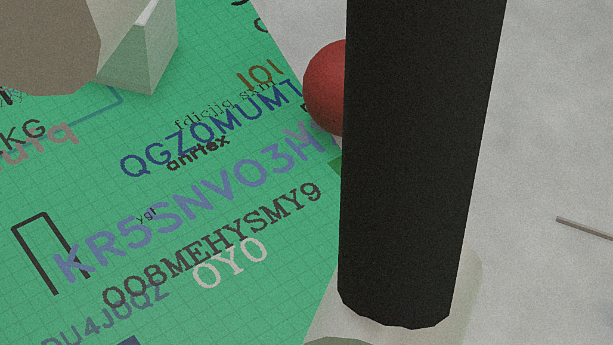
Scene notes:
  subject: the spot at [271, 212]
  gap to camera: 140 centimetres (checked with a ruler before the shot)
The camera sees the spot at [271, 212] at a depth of 140 centimetres.
